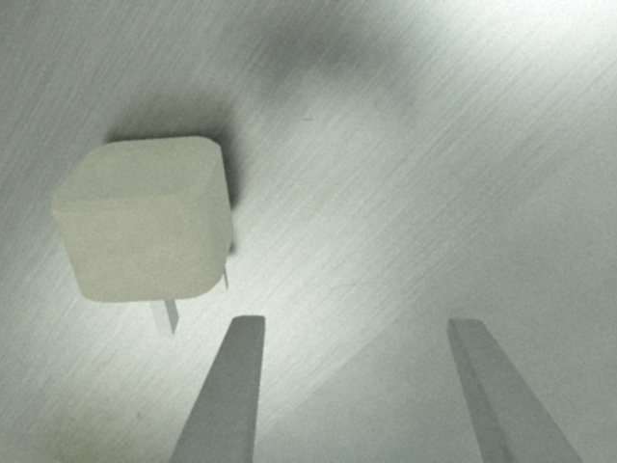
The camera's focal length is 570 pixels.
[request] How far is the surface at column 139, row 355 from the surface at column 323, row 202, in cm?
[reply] 8.9
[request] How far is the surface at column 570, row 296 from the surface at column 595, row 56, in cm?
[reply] 7.8
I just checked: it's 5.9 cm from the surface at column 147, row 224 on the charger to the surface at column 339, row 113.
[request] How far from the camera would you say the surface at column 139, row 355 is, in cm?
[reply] 19.8
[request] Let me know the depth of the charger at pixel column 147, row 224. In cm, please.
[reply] 12.6
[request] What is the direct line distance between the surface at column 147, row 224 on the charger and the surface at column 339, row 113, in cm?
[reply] 5.9
